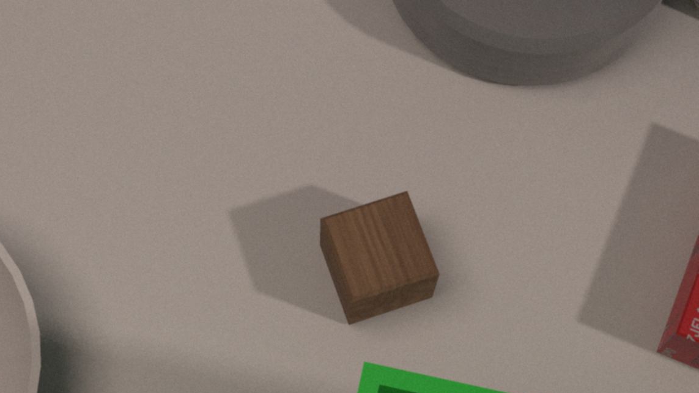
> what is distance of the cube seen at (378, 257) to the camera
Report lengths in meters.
Roughly 0.451 metres
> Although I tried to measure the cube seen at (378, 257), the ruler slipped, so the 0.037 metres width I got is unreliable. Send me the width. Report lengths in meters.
Roughly 0.036 metres
